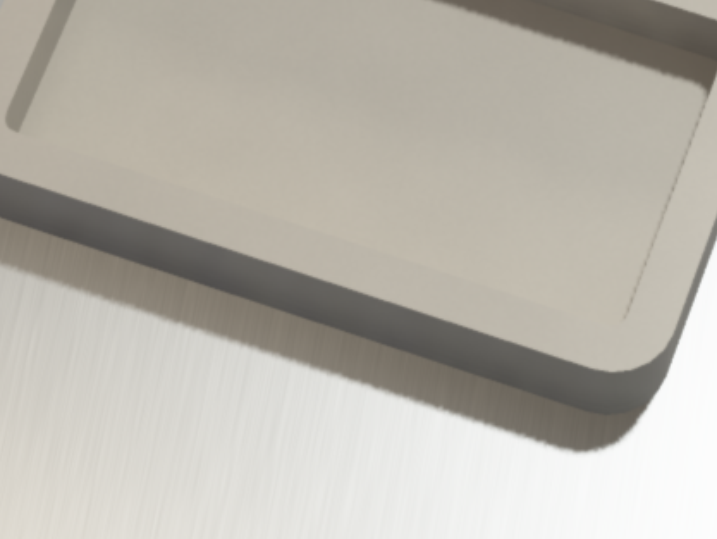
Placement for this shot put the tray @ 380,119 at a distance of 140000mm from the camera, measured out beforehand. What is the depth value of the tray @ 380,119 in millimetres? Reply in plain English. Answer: It looks closer to 726mm, so I'd double-check that 140000mm.
